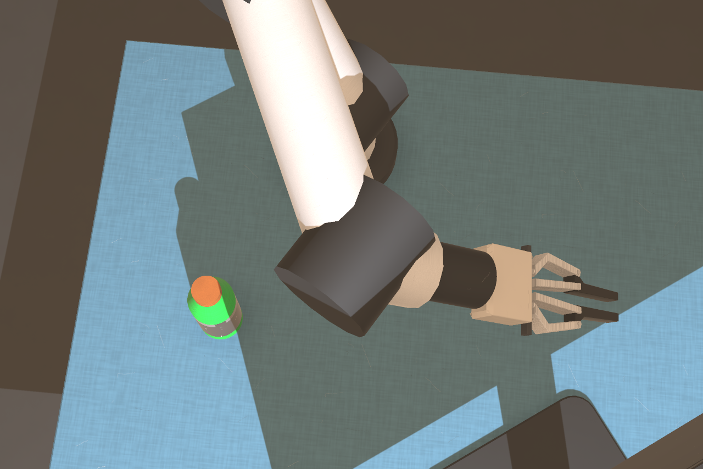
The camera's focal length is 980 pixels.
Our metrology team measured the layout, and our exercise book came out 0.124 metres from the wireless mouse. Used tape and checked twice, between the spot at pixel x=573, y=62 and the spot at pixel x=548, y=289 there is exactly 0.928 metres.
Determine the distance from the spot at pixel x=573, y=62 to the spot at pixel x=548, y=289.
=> 0.928 metres
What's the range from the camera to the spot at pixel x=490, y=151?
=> 0.97 metres
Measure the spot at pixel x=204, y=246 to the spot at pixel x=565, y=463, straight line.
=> 0.388 metres
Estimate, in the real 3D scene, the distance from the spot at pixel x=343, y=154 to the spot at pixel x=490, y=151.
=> 0.32 metres
